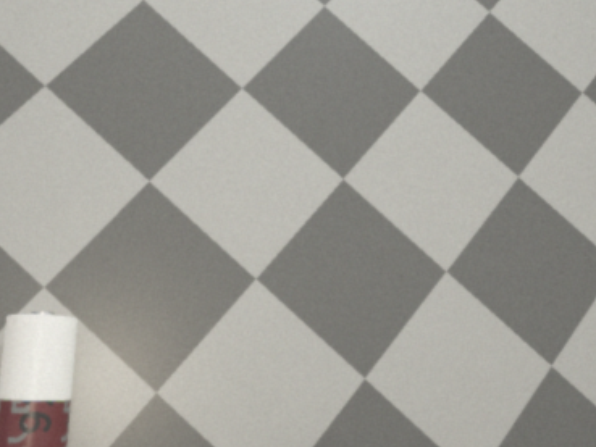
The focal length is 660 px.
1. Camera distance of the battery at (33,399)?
Approximately 16 centimeters.
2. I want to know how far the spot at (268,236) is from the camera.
20 centimeters.
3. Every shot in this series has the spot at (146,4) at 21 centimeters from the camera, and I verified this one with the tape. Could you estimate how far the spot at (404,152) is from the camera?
The camera is 22 centimeters from the spot at (404,152).
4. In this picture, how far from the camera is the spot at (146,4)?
That's 21 centimeters.
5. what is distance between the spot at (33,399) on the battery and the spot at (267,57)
I get 13 centimeters.
